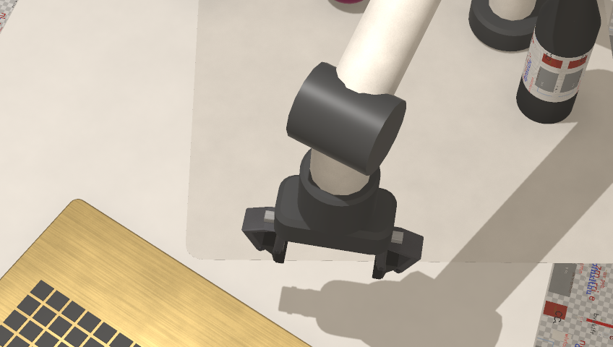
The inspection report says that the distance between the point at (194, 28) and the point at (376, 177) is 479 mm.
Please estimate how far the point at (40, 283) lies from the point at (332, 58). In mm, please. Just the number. 435
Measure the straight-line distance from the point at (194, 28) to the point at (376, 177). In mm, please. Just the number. 479
